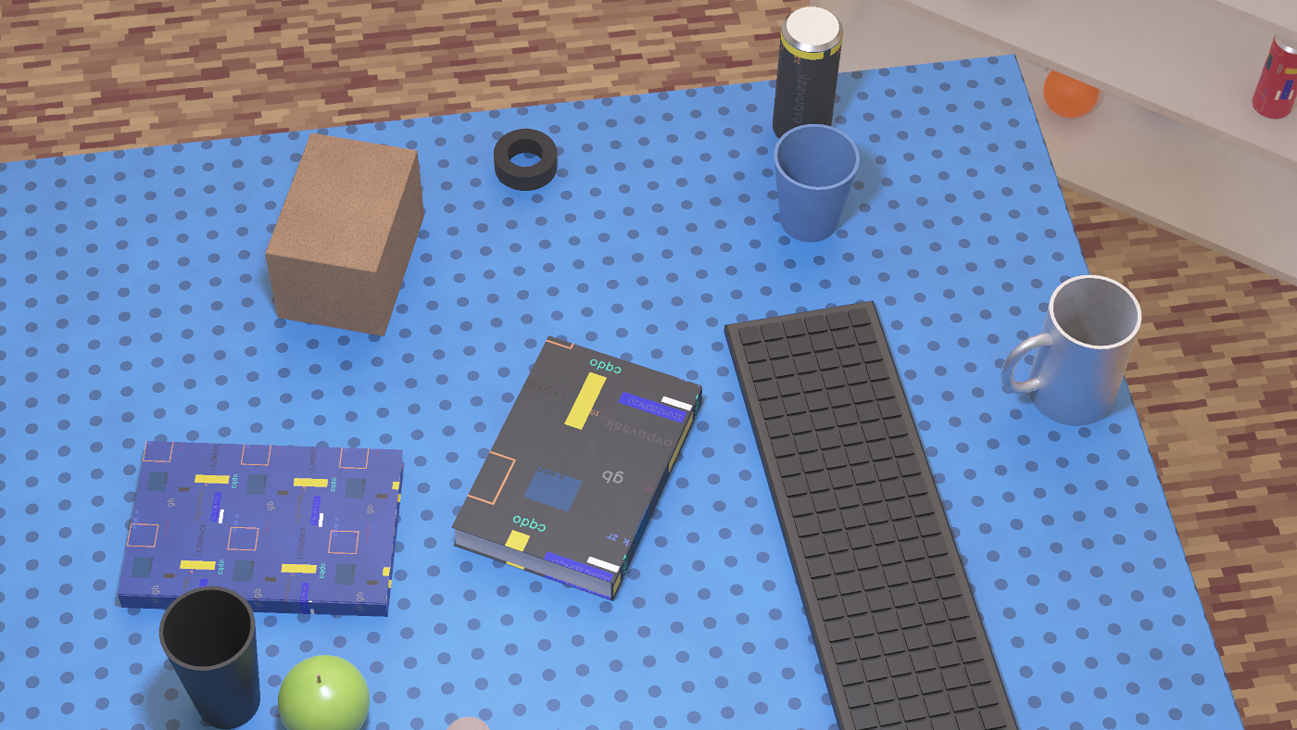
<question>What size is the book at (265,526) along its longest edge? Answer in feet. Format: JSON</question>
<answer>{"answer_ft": 0.7}</answer>
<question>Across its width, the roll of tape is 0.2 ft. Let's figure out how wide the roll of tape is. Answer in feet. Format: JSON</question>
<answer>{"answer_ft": 0.2}</answer>
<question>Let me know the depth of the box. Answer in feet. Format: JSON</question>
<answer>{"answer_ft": 6.7}</answer>
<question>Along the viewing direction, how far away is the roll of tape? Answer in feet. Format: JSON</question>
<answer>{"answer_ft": 7.1}</answer>
